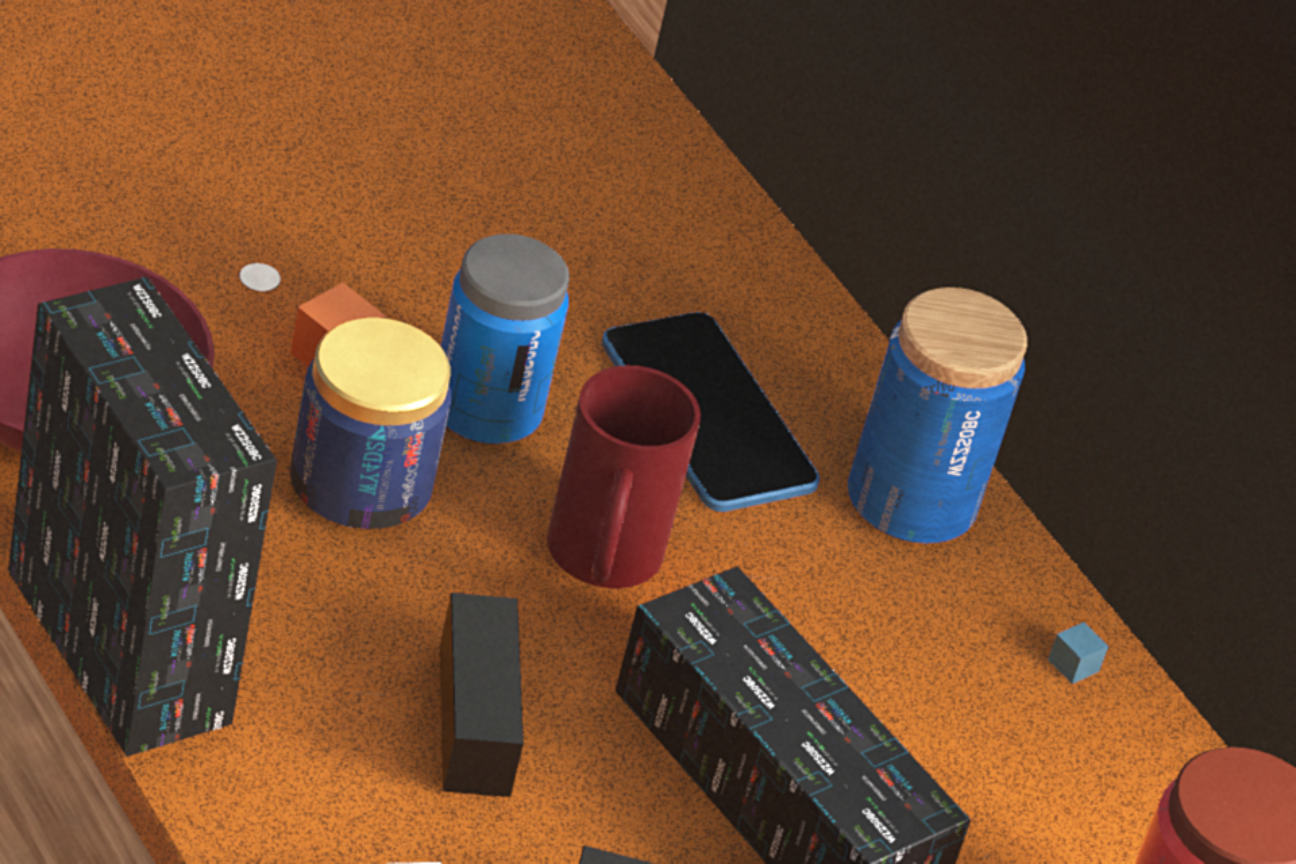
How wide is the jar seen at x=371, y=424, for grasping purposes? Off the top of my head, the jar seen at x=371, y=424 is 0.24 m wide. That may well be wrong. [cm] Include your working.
Distance from the camera ≈ 227.4 cm
Edge pixels: (300, 409), (442, 437)
Apparent size = sqrt((442 - 300)^2 + (437 - 409)^2) = 145 px
Focal length ≈ 4120 px
Actual size = distance from the camera * apparent size / focal length = 227.4 * 145 / 4120 = 8.0 cm
